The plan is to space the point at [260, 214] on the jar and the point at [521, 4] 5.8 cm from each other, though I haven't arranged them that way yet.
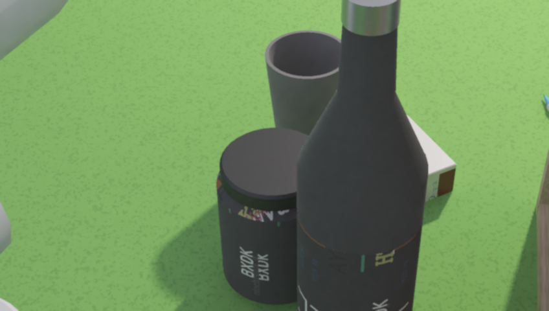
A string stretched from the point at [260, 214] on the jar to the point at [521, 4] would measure 50.4 cm.
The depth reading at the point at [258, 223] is 64.6 cm.
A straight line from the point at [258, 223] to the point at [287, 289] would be 7.1 cm long.
